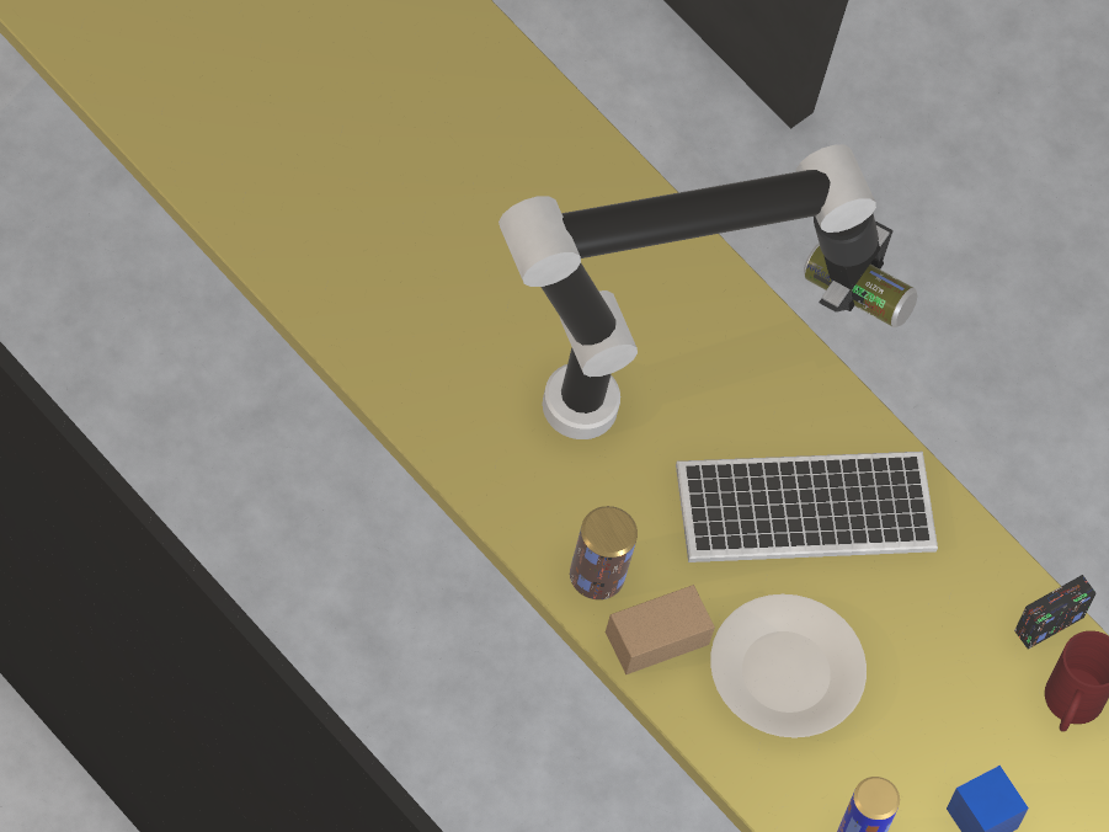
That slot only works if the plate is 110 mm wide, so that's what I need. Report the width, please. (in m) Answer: 0.18 m
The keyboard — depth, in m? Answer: 5.51 m
